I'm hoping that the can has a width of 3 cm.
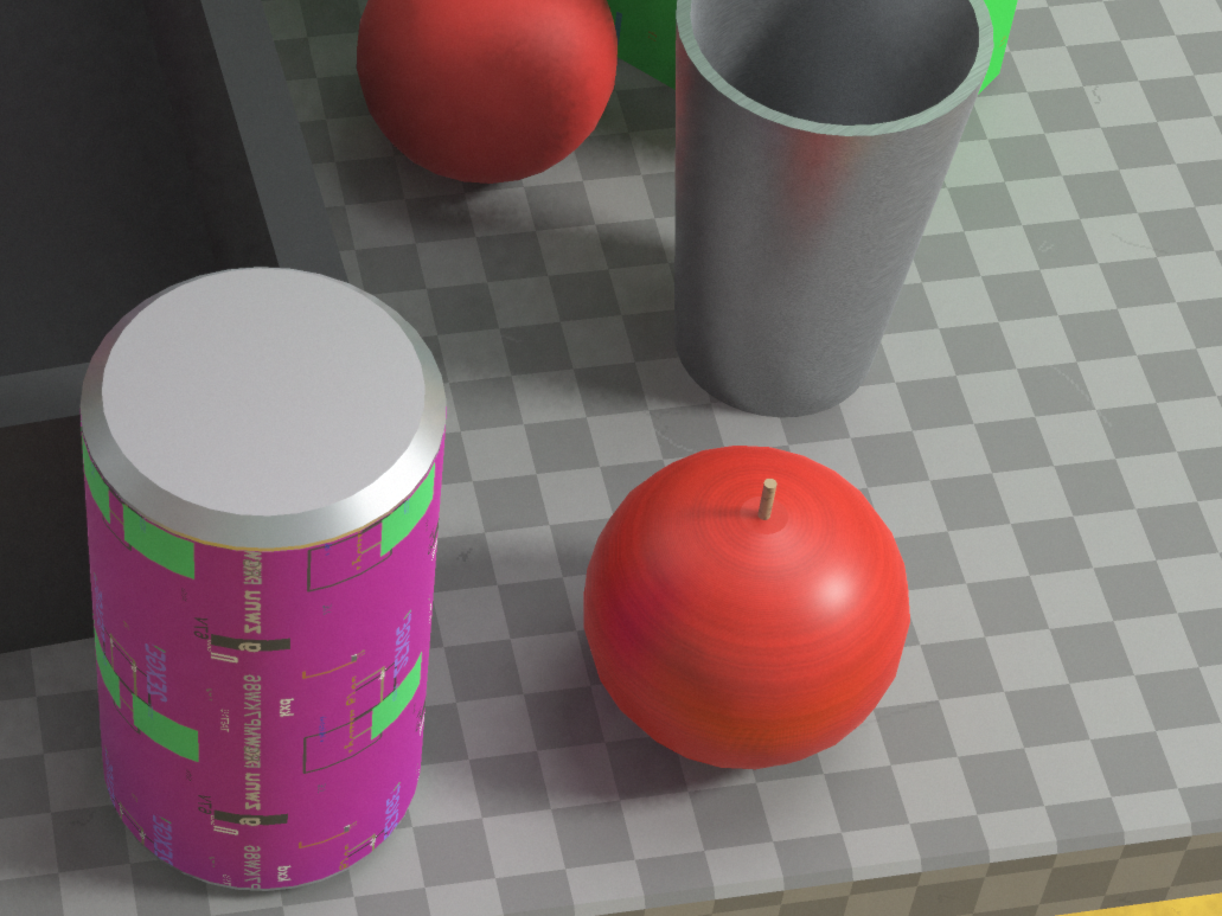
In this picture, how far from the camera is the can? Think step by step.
Physical size ≈ 6.4 cm
Edge pixels: (90, 570), (432, 587)
Size in pixels = √((432 − 90)² + (587 − 570)²) = 342 px
Focal length ≈ 3230 px
Distance = focal length × physical size / size in pixels = 3230 × 6.4 / 342 = 60.4 cm
